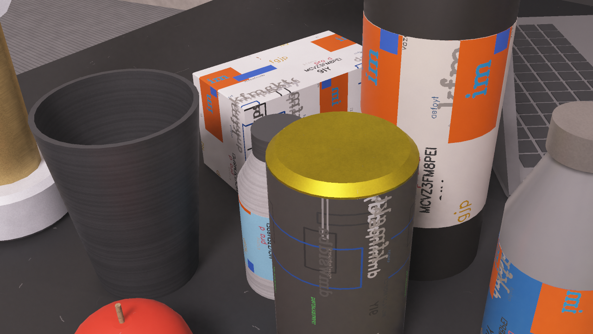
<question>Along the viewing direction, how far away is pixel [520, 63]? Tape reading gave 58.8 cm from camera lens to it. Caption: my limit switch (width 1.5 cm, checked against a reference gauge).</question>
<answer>The camera is 58.8 cm from pixel [520, 63].</answer>
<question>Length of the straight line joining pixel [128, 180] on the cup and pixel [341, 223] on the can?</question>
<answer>11.5 cm</answer>
